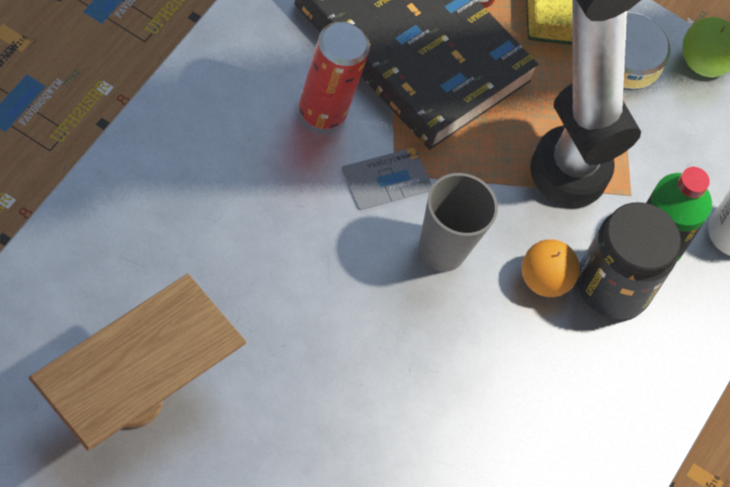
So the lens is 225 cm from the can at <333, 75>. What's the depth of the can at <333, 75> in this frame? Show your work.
Depth ~ 225.0 cm, as given
No estimate is needed, so the answer is 225.0 cm.
